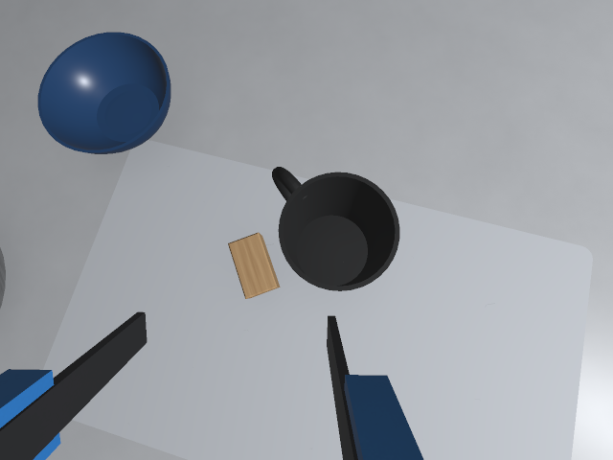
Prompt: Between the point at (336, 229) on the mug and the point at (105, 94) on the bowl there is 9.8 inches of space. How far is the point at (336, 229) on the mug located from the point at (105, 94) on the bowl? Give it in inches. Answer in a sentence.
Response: The stated value is 9.8 inches.

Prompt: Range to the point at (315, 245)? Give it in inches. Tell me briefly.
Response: 9.7 inches.

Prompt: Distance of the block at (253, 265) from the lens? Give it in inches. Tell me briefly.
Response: Depth: 9 inches.

